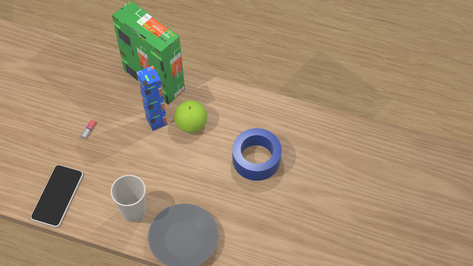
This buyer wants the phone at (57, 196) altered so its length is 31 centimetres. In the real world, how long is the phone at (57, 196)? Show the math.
Depth ≈ 171.1 cm
Endpoints: (43, 223), (70, 167)
Size in pixels = √((70 − 43)² + (223 − 167)²) = 62 px
Focal length ≈ 750 px
Physical size = depth × size in pixels / focal length = 171.1 × 62 / 750 = 14.1 cm
